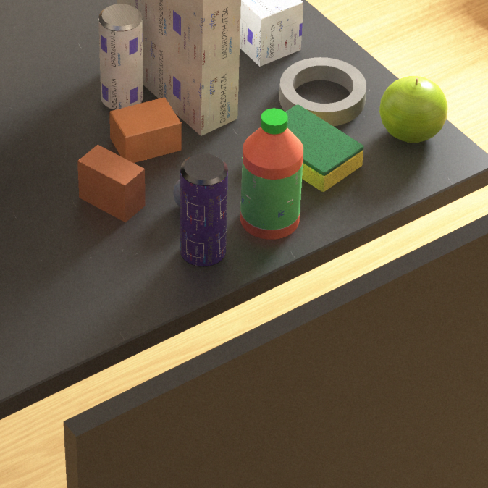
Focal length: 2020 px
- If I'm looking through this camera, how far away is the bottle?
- roughly 2.29 meters
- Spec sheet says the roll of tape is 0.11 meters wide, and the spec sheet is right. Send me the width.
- 0.11 meters
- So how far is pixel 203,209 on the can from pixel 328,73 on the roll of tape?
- roughly 0.38 meters
